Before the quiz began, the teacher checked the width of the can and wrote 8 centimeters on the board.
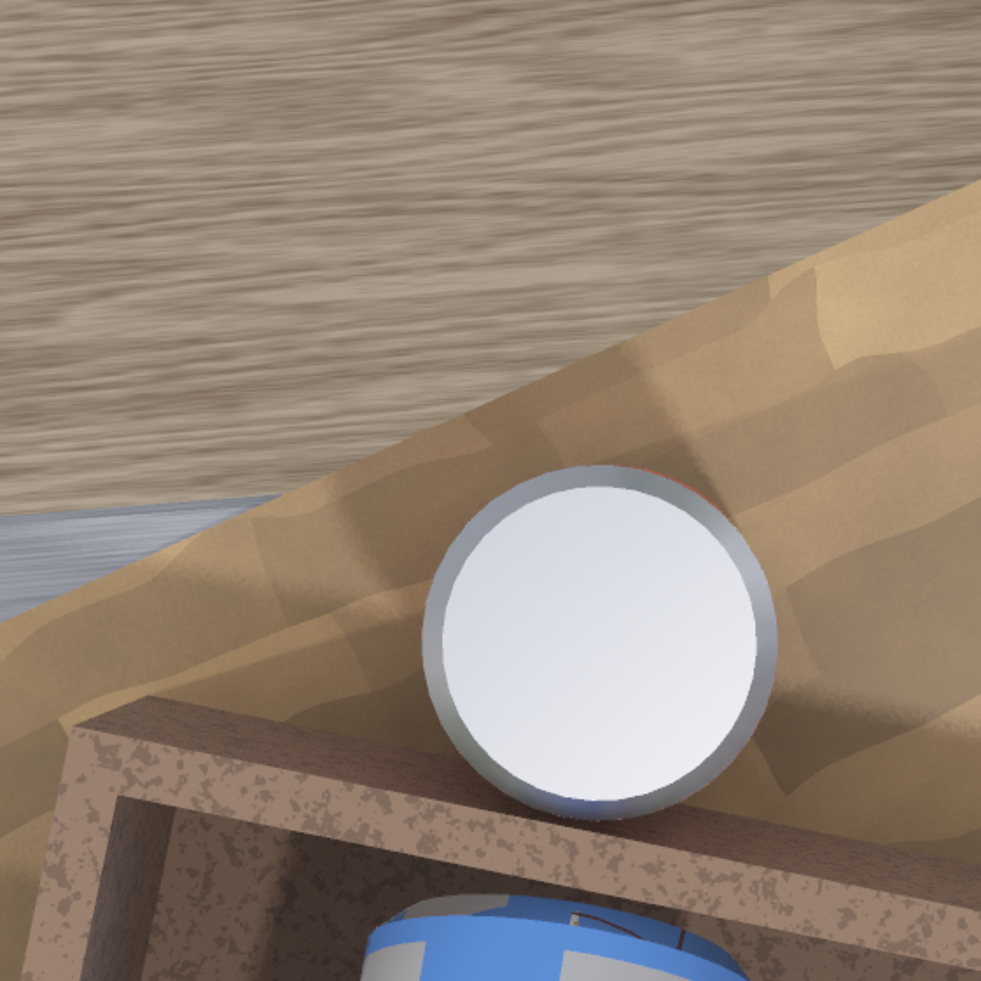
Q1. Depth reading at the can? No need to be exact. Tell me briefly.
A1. The depth is 105 centimeters.

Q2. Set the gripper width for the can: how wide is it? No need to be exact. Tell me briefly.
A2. No need to estimate: it's 8 centimeters.

